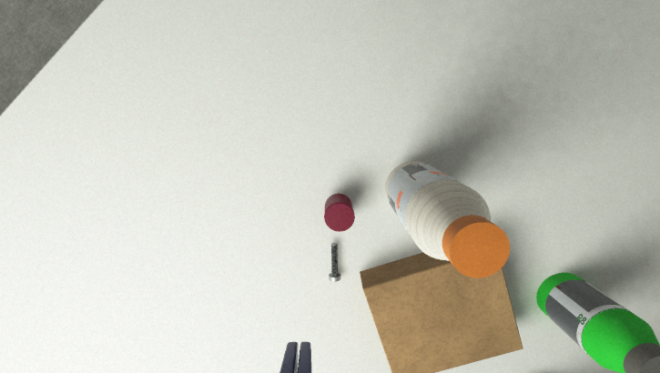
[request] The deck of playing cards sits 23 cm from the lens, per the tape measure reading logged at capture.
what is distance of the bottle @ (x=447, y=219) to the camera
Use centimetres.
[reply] 20.3 cm
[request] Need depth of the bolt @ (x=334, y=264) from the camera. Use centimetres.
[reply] 33.9 cm
